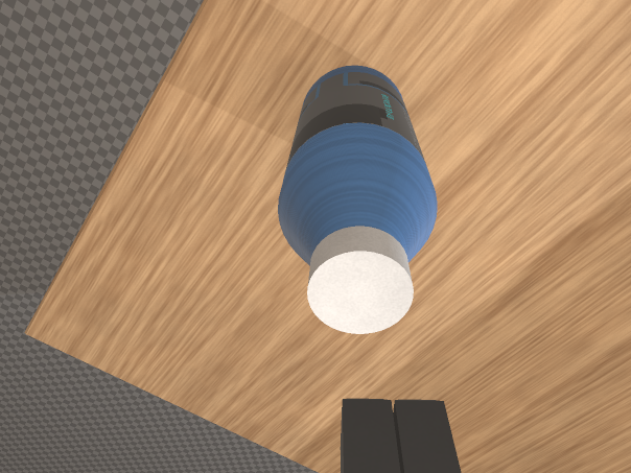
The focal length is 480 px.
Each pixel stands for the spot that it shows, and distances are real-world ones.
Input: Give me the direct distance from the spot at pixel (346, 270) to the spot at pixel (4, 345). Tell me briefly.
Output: roughly 200.9 centimeters
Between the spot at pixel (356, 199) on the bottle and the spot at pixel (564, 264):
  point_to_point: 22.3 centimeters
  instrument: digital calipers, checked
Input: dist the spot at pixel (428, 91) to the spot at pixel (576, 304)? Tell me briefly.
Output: 18.6 centimeters
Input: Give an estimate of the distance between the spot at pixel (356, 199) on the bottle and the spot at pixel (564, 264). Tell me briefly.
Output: I get 22.3 centimeters.
